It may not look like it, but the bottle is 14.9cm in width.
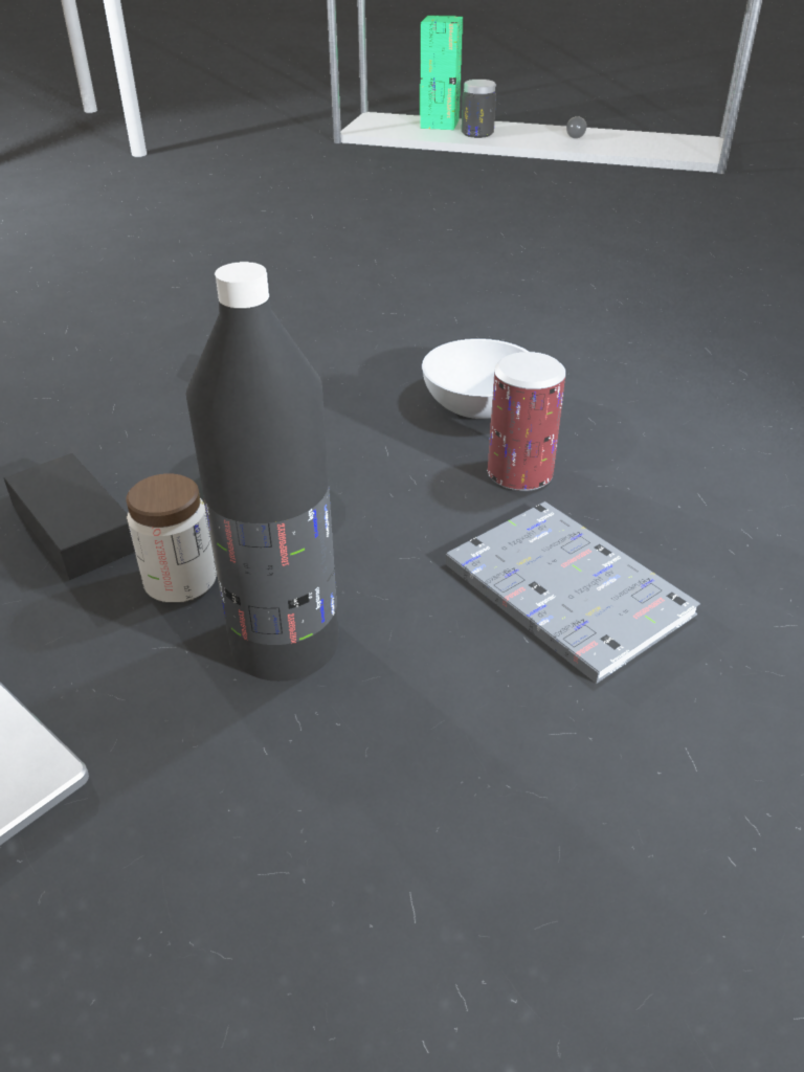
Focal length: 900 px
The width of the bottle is 14.9cm.
